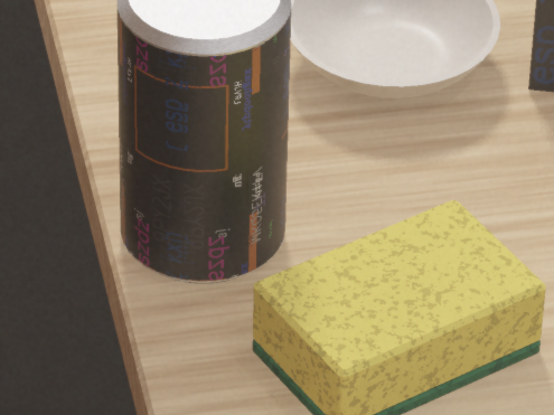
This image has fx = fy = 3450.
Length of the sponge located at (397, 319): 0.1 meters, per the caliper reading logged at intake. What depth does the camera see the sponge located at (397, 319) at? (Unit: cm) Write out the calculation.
True size = 10.0 cm (as stated)
Opposite edges: (273, 373), (521, 261)
Apparent size = √((521 − 273)² + (373 − 261)²) = 272 px
Depth = focal length × true size ÷ apparent size = 3450 × 10.0 ÷ 272 = 126.8 cm
